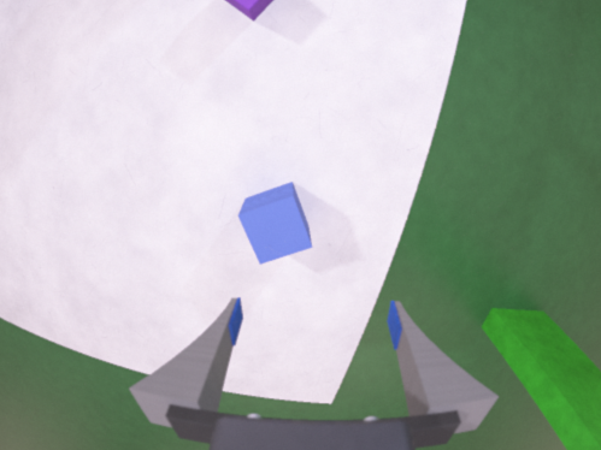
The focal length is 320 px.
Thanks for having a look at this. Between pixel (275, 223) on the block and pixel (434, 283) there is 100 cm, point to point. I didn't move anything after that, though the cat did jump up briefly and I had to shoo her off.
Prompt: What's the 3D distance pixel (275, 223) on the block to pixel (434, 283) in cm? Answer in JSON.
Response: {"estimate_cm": 100}

